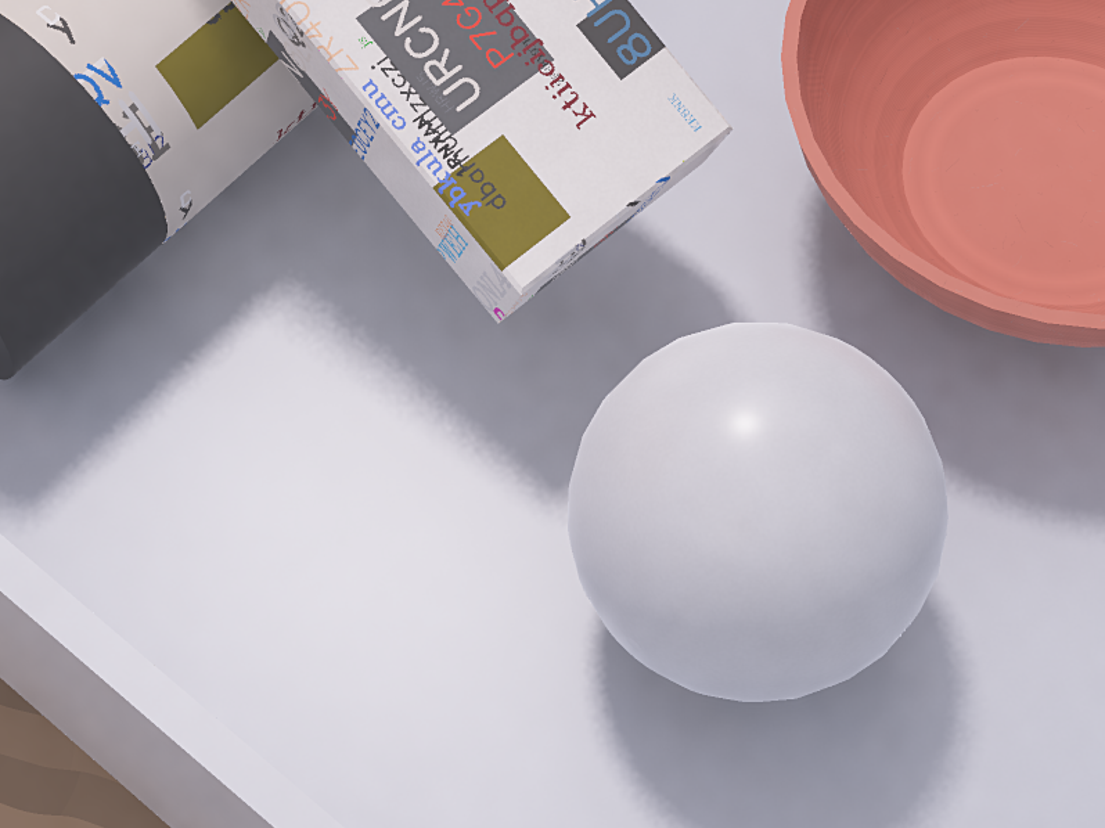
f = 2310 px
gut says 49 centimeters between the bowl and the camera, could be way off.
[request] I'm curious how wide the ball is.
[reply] about 6.5 centimeters
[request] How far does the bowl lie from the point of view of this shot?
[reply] about 47.9 centimeters
